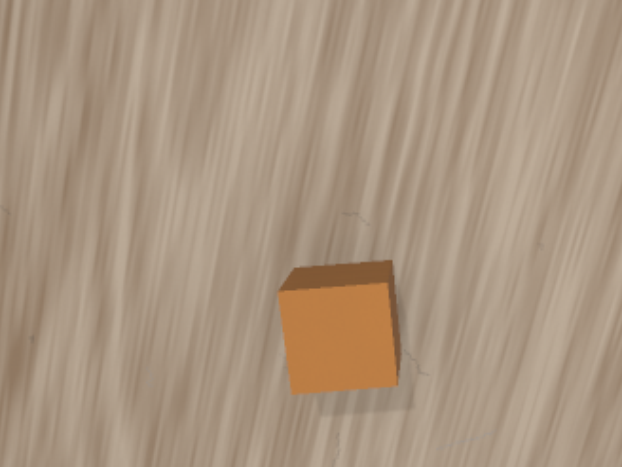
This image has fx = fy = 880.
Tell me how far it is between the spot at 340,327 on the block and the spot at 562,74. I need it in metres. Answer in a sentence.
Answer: From the spot at 340,327 on the block to the spot at 562,74 it is 0.075 metres.
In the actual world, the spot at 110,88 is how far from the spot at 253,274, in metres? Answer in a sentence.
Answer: A string stretched from the spot at 110,88 to the spot at 253,274 would measure 0.051 metres.
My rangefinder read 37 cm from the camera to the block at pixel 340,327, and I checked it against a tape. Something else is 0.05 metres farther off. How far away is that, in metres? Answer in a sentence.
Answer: That comes to 0.42 metres.
